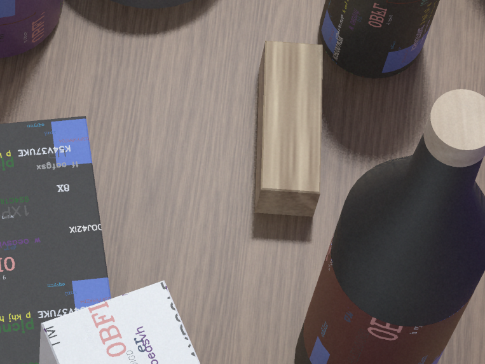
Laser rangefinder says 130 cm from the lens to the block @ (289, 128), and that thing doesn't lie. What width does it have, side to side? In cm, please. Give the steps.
Depth: about 130.0 cm (your figure)
Opposite edges: (257, 127), (321, 129)
Apparent size = sqrt((321 - 257)^2 + (129 - 127)^2) = 64 px
Focal length: about 2180 px
Real size = depth * apparent size / focal length = 130.0 * 64 / 2180 = 3.8 cm
